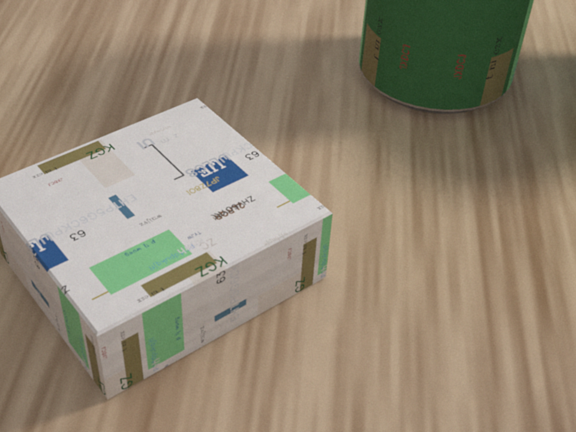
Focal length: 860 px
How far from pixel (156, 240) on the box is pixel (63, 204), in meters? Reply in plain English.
Measured point to point, pixel (156, 240) on the box and pixel (63, 204) are 0.034 m apart.
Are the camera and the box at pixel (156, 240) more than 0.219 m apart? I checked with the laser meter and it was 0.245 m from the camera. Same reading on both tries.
Yes
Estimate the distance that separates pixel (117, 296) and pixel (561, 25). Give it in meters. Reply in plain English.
A straight line from pixel (117, 296) to pixel (561, 25) would be 0.265 m long.
